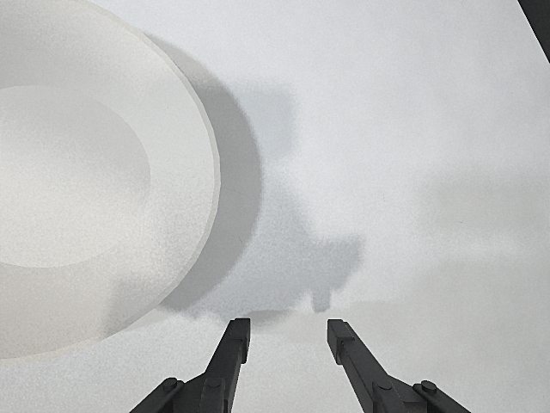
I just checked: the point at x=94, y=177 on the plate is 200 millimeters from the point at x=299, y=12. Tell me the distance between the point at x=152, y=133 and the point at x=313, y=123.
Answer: Approx. 123 millimeters.
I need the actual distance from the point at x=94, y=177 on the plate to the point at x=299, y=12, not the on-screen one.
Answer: 200 millimeters.
